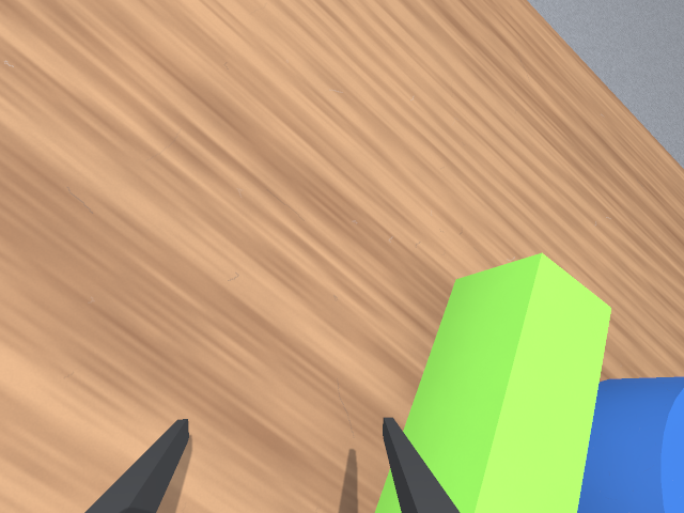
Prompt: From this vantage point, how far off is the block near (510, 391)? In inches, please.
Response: Seen from the camera, the block near (510, 391) lies at a depth of 6.9 in.

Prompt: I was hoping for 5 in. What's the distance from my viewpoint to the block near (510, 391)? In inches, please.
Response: The scene depth at the block near (510, 391) is 6.9 in.

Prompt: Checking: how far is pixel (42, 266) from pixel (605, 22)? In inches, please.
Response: The 3D distance between pixel (42, 266) and pixel (605, 22) comes to 98.9 in.

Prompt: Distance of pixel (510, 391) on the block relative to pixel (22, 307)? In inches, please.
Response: Taking depth into account, pixel (510, 391) on the block and pixel (22, 307) are 6.7 in apart.

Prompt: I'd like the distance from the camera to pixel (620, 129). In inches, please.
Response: Pixel (620, 129) sits 14.2 in from the camera.

